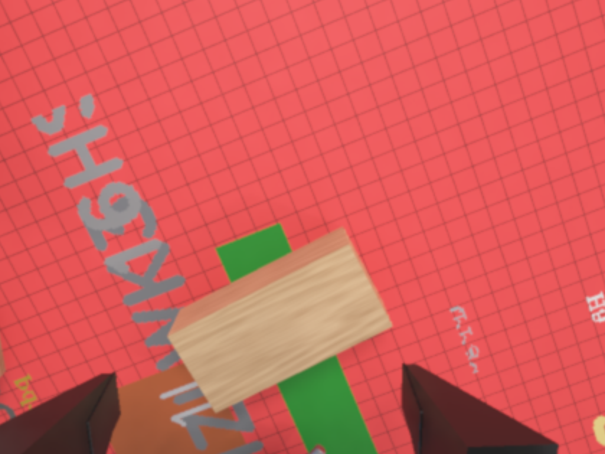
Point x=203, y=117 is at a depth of 202 mm.
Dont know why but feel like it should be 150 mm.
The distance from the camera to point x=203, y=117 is 202 mm.
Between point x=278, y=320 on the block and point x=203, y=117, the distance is 75 mm.
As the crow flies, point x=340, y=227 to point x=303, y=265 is 27 mm.
